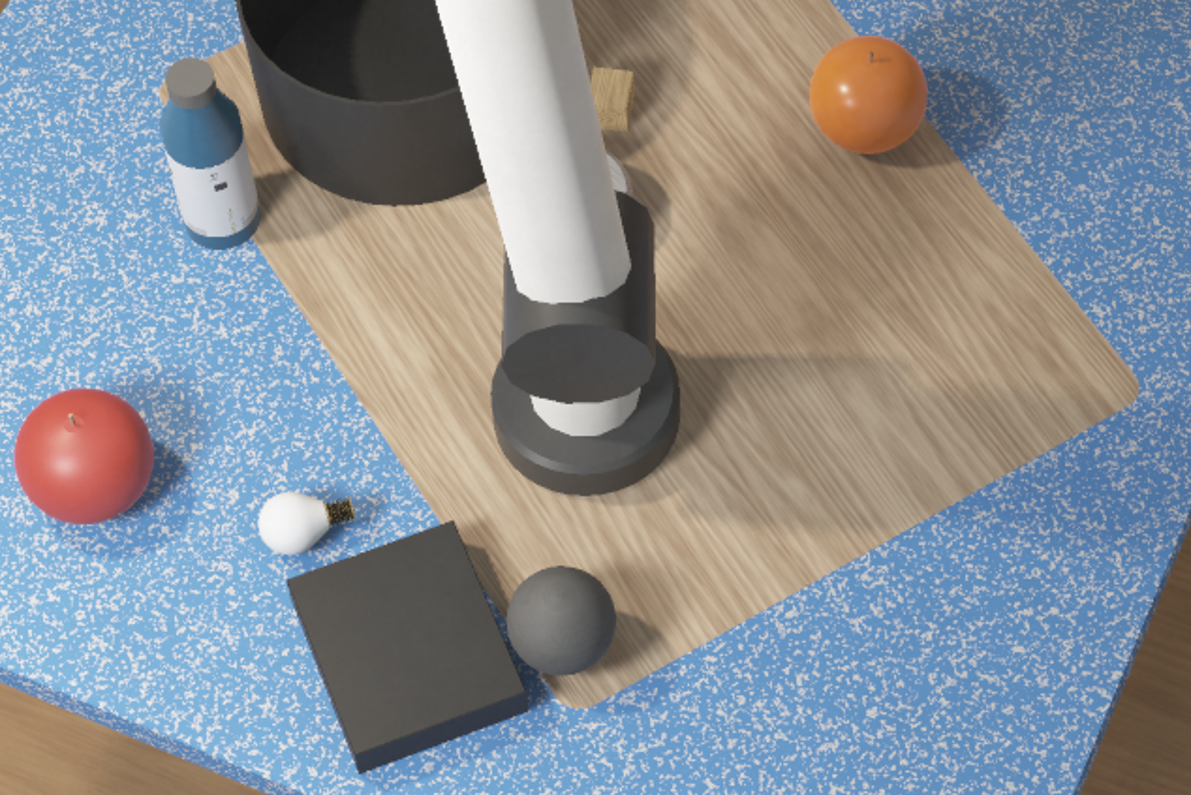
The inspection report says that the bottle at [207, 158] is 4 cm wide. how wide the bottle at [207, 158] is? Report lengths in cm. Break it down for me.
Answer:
Actual size = 4.0 cm (given)
So the width is 4.0 cm.
